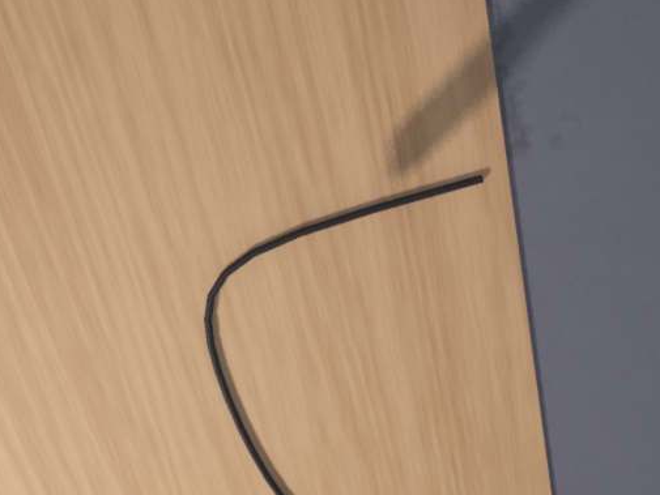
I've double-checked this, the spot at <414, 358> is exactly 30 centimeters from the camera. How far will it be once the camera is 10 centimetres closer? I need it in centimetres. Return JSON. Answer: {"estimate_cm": 20}
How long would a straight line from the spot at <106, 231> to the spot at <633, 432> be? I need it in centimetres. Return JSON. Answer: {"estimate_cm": 32}
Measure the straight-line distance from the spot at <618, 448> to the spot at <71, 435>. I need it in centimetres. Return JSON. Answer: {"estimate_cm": 31.9}
